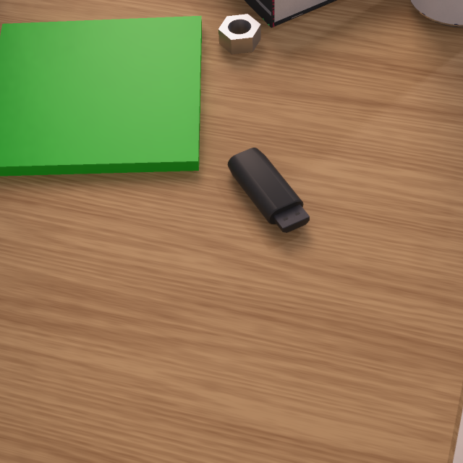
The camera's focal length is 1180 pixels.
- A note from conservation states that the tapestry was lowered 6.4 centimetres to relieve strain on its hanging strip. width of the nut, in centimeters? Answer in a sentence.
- I'd say 2.2 cm.
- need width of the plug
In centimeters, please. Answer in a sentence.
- My estimate is 1.8 cm.
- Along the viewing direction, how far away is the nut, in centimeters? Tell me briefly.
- About 61.4 cm from the camera.
